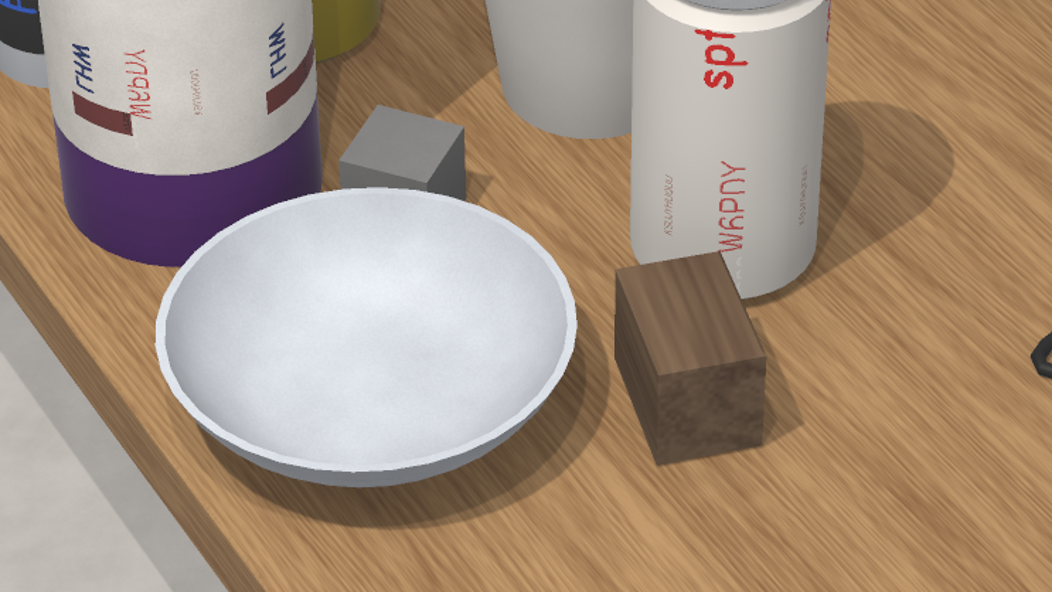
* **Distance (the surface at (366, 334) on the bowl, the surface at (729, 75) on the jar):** 15 centimeters
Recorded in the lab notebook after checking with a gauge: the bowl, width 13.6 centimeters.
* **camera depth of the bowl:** 116.8 centimeters
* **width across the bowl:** 13.6 centimeters
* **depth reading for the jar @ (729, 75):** 111.8 centimeters
